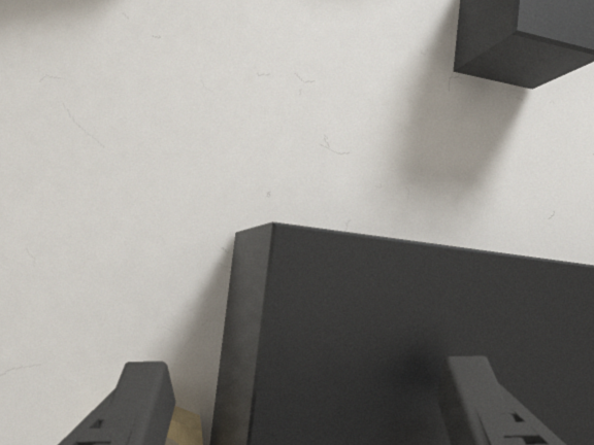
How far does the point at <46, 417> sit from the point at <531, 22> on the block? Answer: 21.7 cm
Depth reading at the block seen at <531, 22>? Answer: 17.3 cm
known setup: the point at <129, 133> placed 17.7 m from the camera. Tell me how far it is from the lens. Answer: I think there's been a mix-up: it looks like 17.7 cm, not 17.7 m.
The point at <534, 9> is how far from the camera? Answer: 17.4 cm
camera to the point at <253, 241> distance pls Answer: 13.7 cm
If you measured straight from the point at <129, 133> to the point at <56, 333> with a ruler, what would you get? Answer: 7.5 cm
